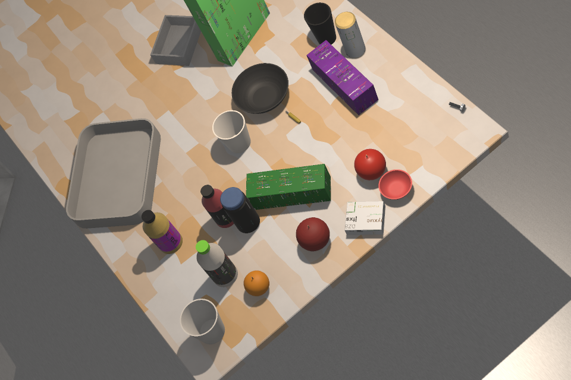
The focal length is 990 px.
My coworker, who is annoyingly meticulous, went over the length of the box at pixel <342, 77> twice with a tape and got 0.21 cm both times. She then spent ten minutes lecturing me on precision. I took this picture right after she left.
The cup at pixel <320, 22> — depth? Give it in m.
approximately 2.6 m

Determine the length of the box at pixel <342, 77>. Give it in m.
It looks closer to 0.21 m, so I'd double-check that 0.21 cm.

